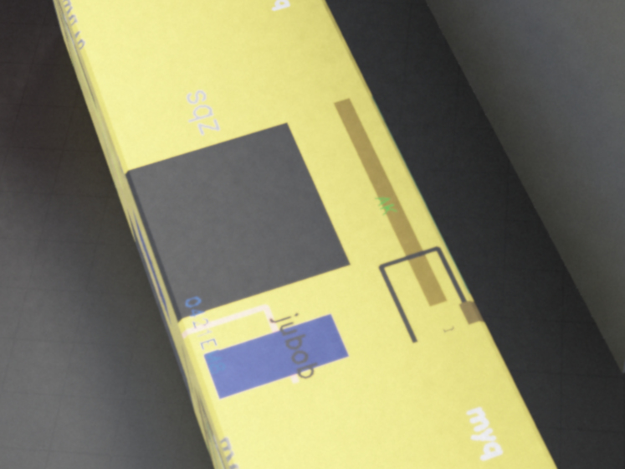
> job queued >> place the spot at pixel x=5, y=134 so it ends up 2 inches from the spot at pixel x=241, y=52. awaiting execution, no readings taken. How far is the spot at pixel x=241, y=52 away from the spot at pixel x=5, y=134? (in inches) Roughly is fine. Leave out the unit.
3
